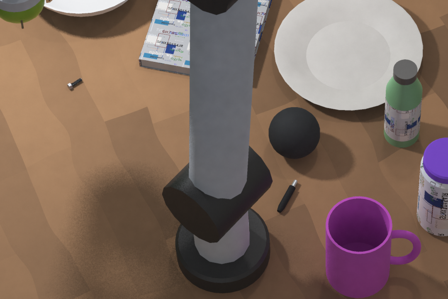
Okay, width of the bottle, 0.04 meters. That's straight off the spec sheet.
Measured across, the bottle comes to 0.04 meters.
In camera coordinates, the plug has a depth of 2.16 meters.
